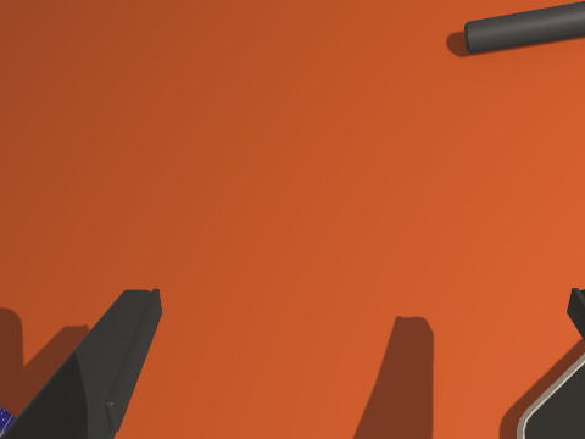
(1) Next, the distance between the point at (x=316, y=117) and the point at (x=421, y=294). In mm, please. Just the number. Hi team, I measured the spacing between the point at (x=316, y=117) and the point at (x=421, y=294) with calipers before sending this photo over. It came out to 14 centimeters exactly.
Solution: 140
